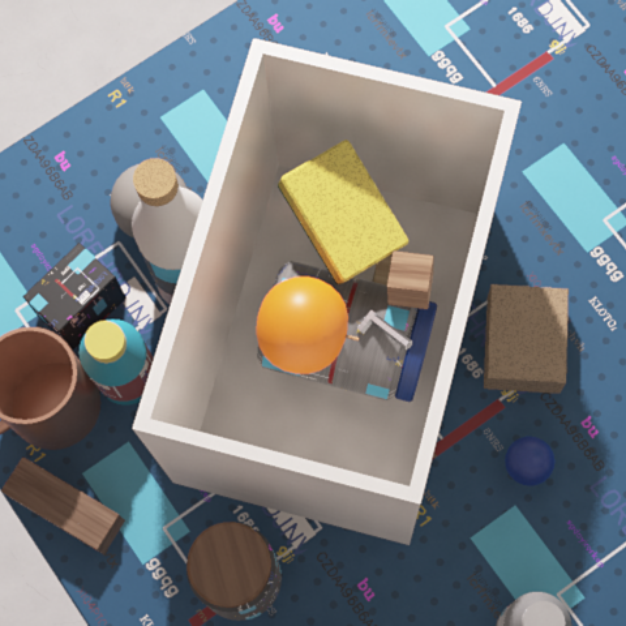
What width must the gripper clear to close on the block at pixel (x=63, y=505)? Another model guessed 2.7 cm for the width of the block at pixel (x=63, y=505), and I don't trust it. 3.2 cm, roughly.
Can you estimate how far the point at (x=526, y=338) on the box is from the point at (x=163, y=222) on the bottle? 31.8 cm
